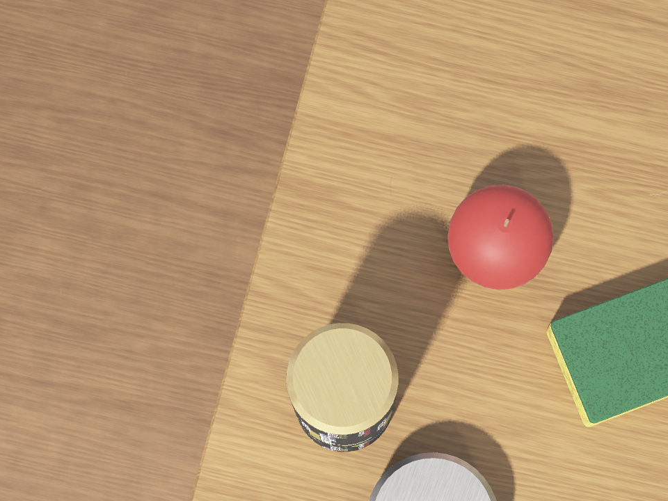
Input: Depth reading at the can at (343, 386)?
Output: 80 cm
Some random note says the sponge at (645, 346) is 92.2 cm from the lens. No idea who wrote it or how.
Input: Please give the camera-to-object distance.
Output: 89.7 cm
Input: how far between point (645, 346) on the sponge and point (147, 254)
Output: 102.2 cm
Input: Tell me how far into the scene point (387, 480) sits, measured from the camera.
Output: 87.3 cm
